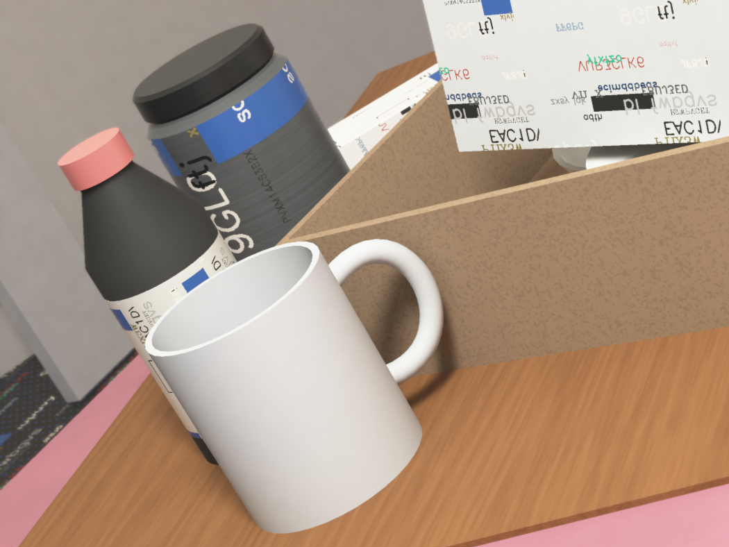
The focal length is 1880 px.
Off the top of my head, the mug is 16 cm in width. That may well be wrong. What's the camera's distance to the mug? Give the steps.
Actual span ~ 11.4 cm
Edge pixels: (205, 441), (439, 293)
Span in pixels = sqrt((439 - 205)**2 + (441 - 293)**2) = 277 px
Depth = focal length * actual span / span in pixels = 1880 * 11.4 / 277 = 77.4 cm
